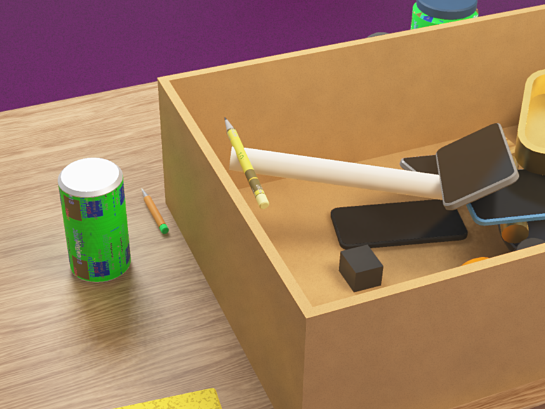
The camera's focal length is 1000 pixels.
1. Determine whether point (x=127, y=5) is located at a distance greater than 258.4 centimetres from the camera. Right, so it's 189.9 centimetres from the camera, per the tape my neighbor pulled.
no
